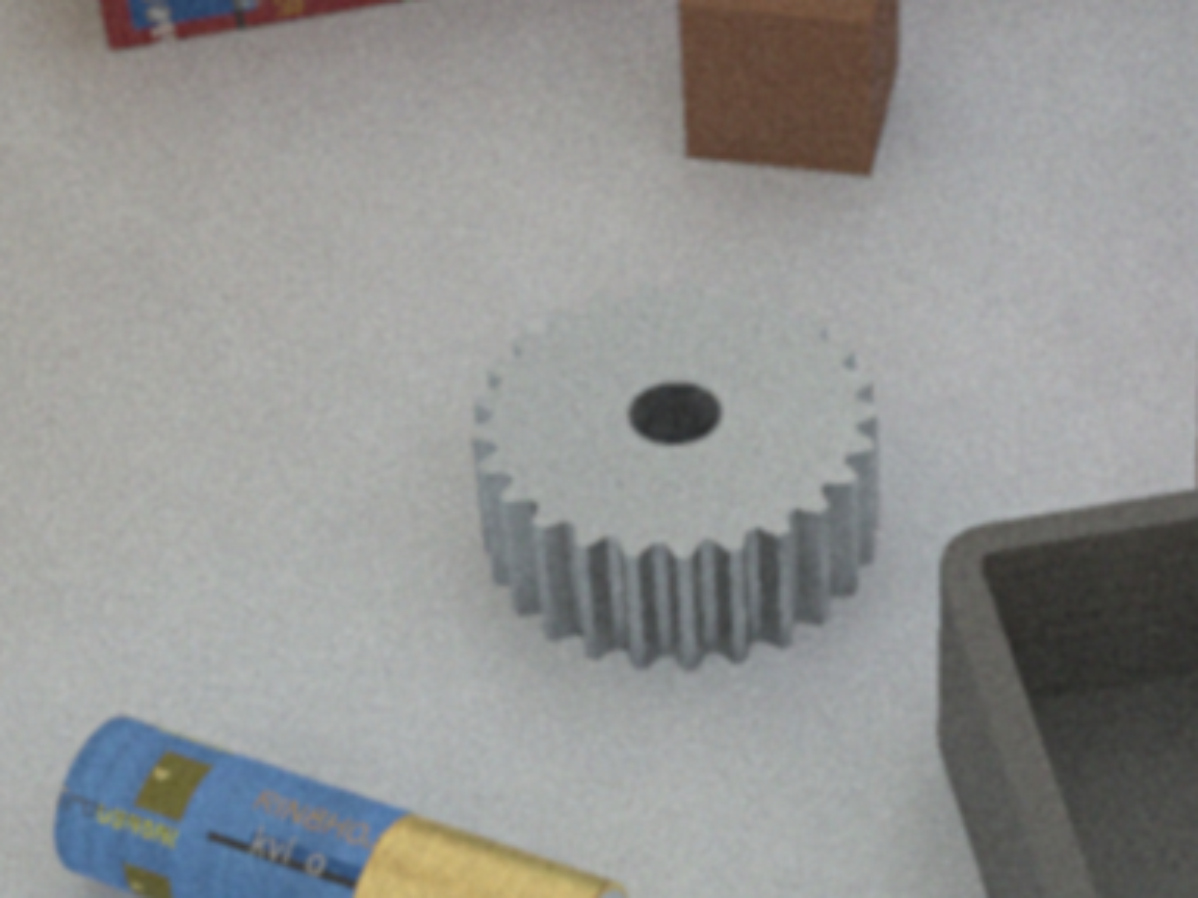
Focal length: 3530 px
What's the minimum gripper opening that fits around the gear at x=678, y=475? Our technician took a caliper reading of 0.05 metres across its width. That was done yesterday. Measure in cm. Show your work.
Actual size = 5.0 cm (your figure)
Answer: 5.0 cm
